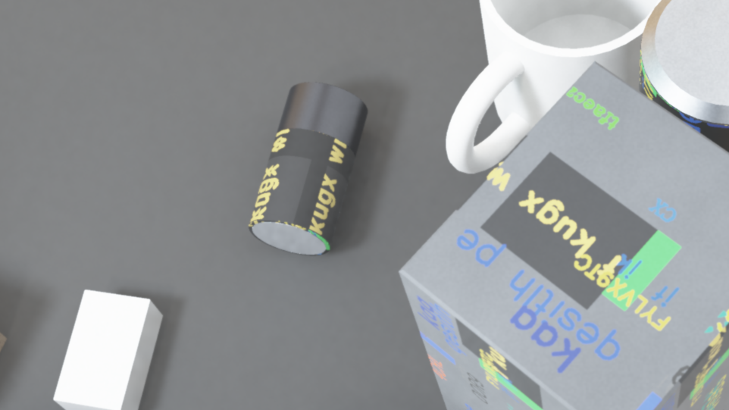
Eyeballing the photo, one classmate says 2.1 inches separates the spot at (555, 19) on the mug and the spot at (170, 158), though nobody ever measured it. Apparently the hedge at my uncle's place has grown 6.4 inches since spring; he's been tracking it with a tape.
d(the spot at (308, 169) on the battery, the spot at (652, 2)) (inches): 5.7
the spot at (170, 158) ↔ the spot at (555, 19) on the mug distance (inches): 6.7
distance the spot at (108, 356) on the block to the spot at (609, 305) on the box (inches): 10.8
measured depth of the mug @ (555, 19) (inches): 23.8
